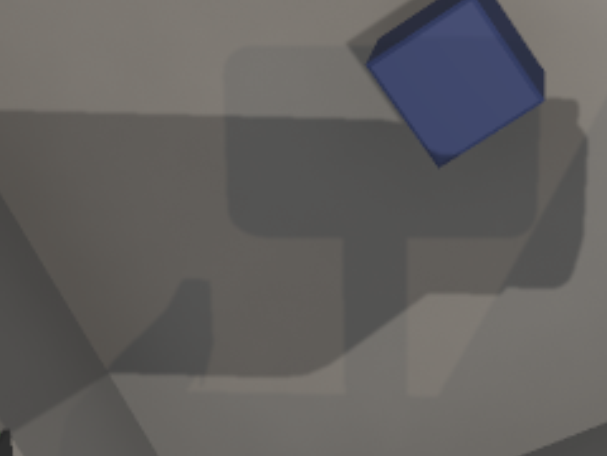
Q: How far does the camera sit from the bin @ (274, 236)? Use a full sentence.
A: The distance from the camera to the bin @ (274, 236) is 0.39 metres.
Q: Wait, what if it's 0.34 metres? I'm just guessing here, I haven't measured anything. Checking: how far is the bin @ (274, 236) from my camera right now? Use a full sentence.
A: The depth of the bin @ (274, 236) is 0.39 metres.
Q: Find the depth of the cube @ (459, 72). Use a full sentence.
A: Seen from the camera, the cube @ (459, 72) lies at a depth of 0.333 metres.
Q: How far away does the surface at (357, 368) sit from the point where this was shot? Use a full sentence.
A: Along the camera's viewing axis, the surface at (357, 368) is 0.401 metres out.
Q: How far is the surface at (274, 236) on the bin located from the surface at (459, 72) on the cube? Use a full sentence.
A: Between the surface at (274, 236) on the bin and the surface at (459, 72) on the cube, the distance is 0.083 metres.
